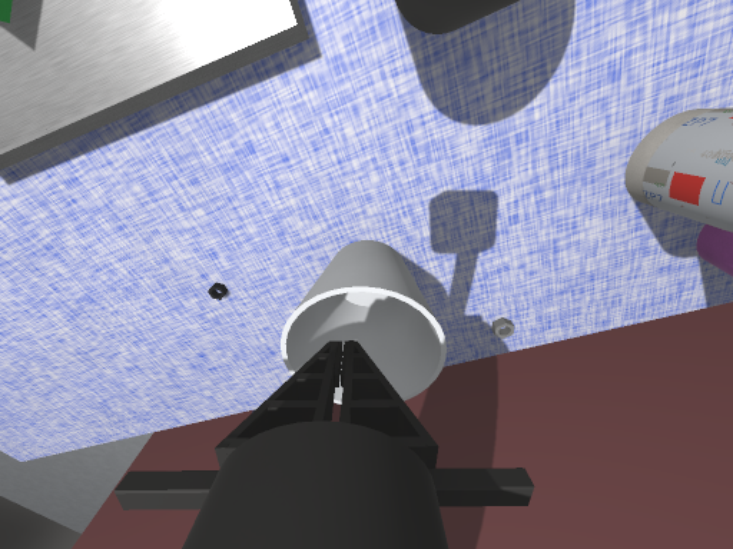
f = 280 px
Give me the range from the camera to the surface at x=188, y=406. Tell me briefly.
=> It's roughly 33.1 cm from the lens.
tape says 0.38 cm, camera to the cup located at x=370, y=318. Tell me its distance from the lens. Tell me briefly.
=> That 0.38 cm doesn't fit this picture. I'd estimate 23.1 cm.
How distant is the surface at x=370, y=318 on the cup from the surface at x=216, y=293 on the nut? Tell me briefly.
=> Around 13.7 cm, point to point.
